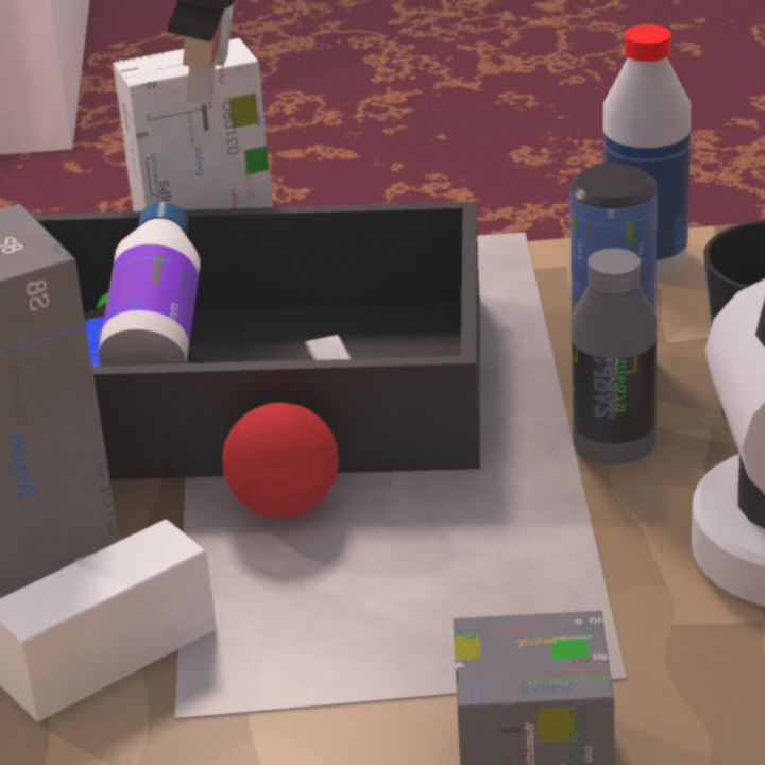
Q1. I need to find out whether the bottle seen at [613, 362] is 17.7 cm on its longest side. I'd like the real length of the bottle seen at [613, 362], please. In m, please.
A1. 0.132 m

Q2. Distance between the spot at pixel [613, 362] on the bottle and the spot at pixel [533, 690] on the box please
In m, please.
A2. 0.285 m

